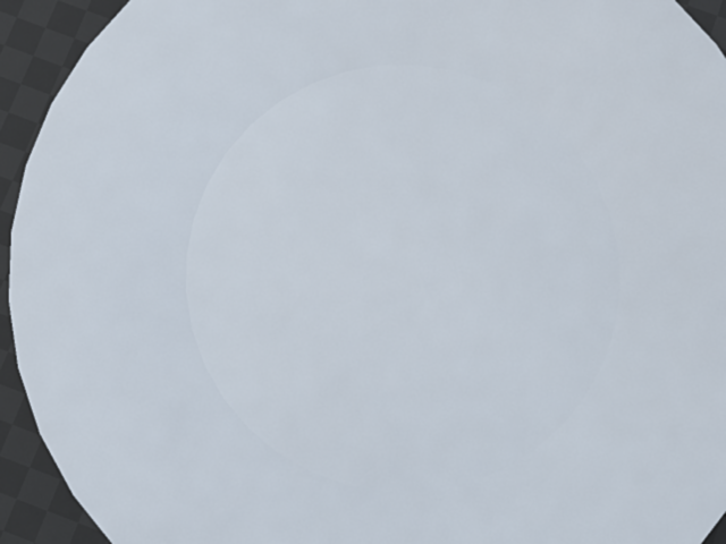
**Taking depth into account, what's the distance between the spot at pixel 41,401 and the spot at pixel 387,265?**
about 0.102 m

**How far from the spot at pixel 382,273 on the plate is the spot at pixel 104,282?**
about 0.078 m

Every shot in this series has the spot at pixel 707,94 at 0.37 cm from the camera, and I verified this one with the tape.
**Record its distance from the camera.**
That 0.37 cm doesn't fit this picture. I'd estimate 0.368 m.

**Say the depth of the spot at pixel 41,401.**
about 0.35 m

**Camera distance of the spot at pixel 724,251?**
about 0.364 m

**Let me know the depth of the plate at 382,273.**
about 0.372 m

